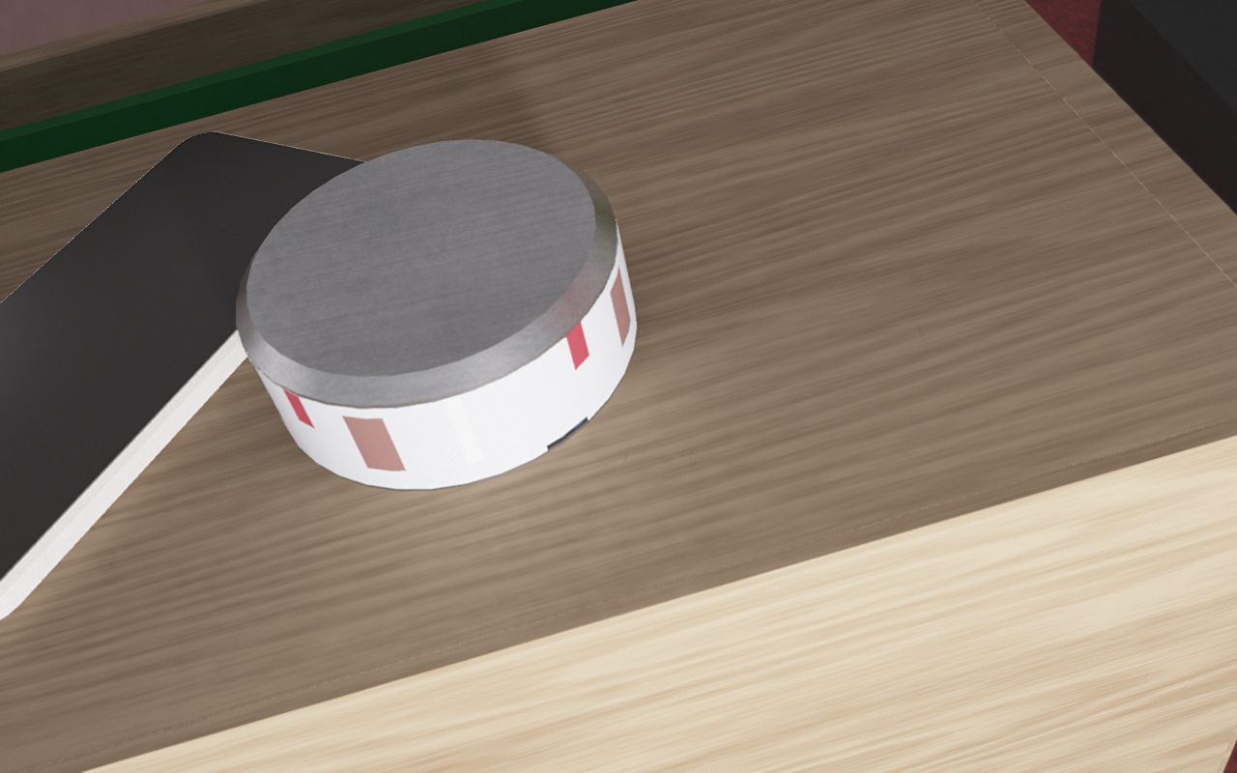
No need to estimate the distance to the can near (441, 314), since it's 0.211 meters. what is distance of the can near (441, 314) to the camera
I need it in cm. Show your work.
Depth = 21.1 cm (given)
No estimate is needed, so the answer is 21.1 cm.
